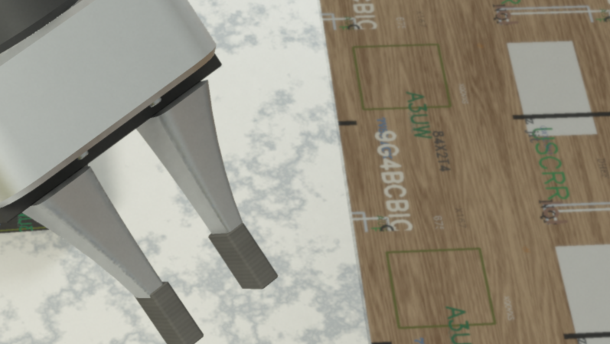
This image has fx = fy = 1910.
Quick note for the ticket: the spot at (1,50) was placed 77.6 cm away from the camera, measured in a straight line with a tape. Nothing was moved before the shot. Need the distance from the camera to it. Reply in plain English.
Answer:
The spot at (1,50) sits 77.6 cm from the camera.
